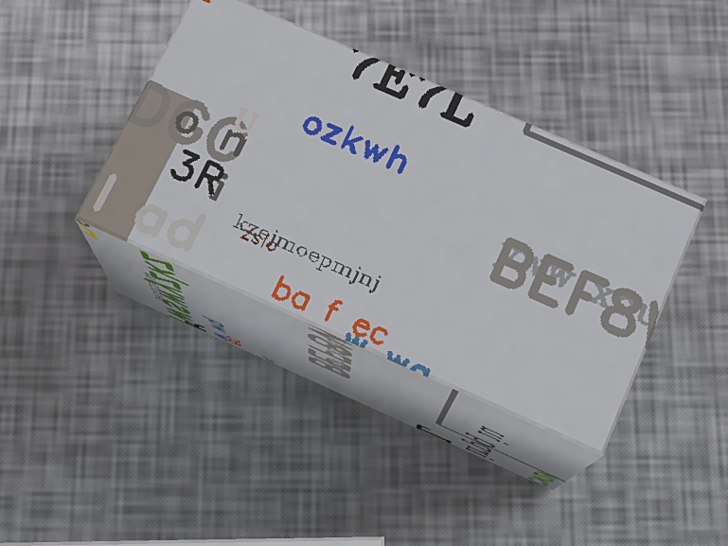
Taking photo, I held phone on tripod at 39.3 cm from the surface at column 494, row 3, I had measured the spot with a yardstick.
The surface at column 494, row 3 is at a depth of 39.3 cm.
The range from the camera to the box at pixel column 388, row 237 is 30.5 cm.
